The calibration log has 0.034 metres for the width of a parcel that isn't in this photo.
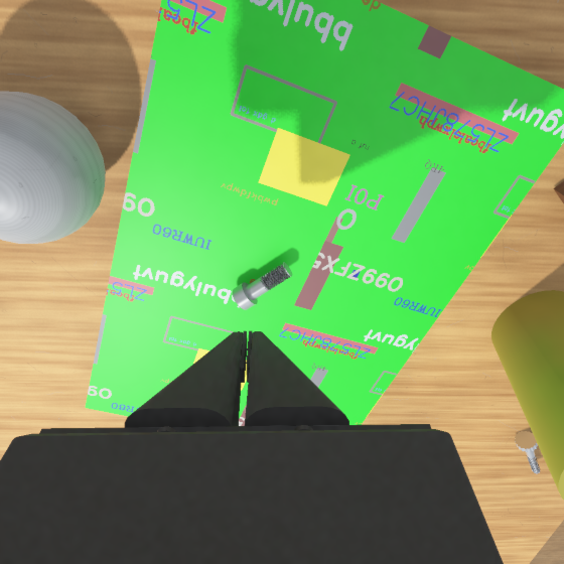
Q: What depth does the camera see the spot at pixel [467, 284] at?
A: 0.243 metres
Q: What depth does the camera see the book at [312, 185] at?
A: 0.19 metres
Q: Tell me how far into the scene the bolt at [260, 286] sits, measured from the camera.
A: 0.206 metres
